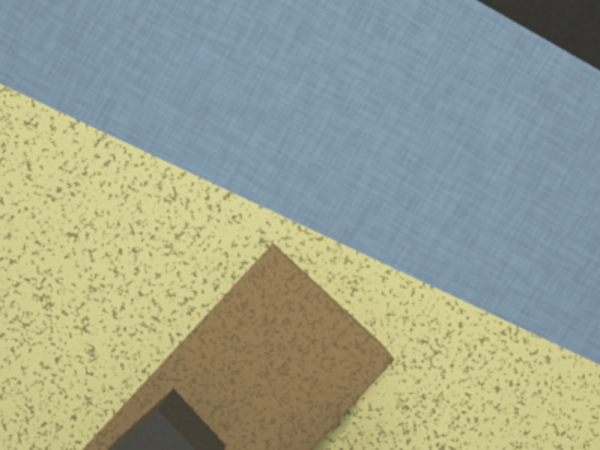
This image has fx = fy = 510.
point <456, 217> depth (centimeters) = 30.7
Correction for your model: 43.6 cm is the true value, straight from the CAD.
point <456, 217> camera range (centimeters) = 43.6
